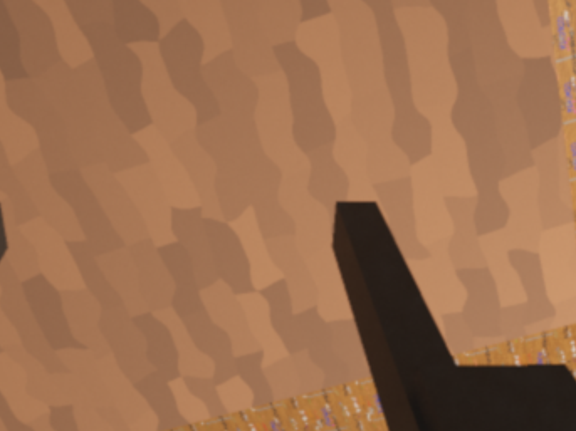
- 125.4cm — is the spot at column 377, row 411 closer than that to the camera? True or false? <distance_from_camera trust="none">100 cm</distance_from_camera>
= False.
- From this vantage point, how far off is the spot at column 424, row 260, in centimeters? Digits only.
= 47.8
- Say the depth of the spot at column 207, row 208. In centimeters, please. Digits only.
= 43.5
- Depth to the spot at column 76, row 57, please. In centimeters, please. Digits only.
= 36.8
